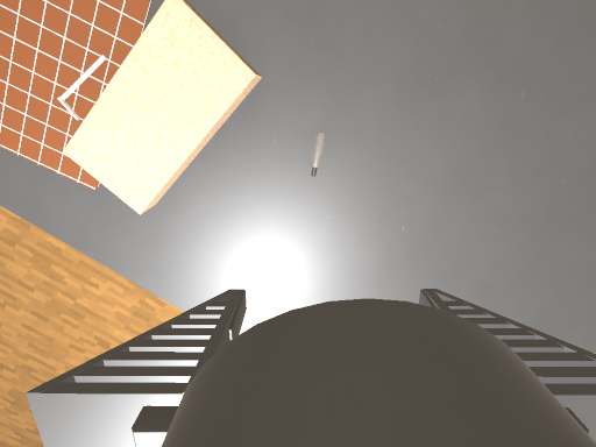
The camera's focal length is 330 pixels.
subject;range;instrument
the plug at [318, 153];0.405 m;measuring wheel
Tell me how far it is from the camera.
The depth is 0.405 m.

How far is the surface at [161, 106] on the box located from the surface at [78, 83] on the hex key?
It comes to 0.125 m.

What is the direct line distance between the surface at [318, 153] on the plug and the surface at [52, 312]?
I get 1.59 m.

